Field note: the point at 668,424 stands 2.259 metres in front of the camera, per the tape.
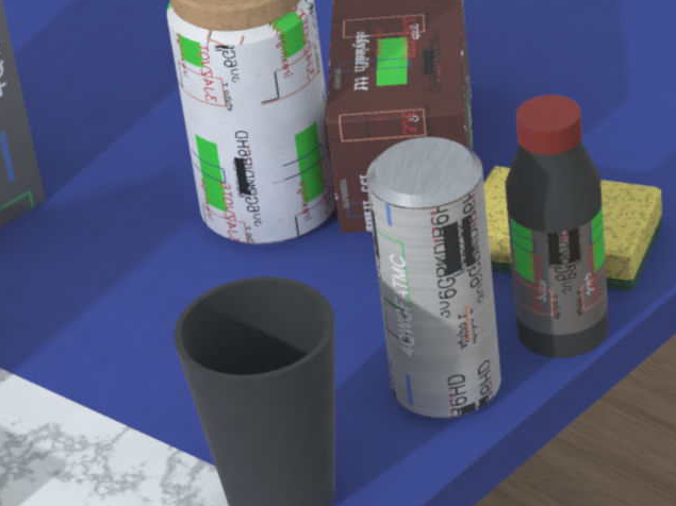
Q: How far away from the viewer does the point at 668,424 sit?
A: 2.259 metres.
